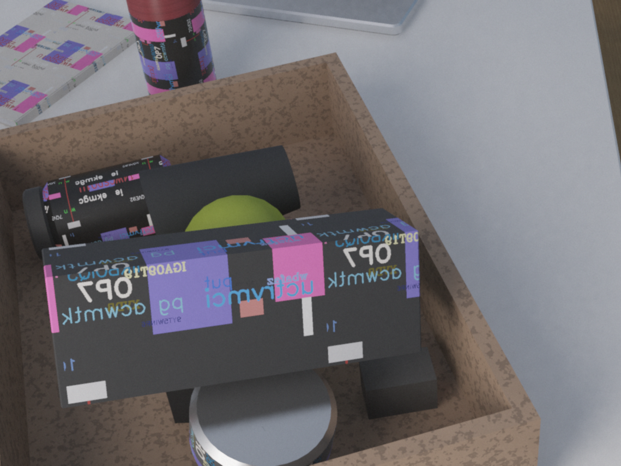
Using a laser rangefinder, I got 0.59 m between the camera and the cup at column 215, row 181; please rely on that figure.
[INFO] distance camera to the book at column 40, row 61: 0.85 m
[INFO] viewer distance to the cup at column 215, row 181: 0.59 m
